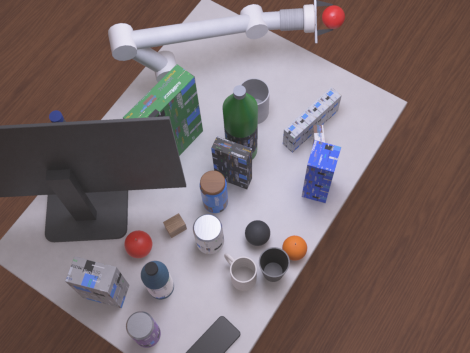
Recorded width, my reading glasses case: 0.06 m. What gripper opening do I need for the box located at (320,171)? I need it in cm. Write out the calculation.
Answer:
Depth ≈ 153.3 cm
Endpoints: (306, 167), (333, 175)
Size in pixels = √((333 - 306)² + (175 - 167)²) = 28 px
Focal length ≈ 630 px
Actual size = depth × size in pixels / focal length = 153.3 × 28 / 630 = 6.8 cm
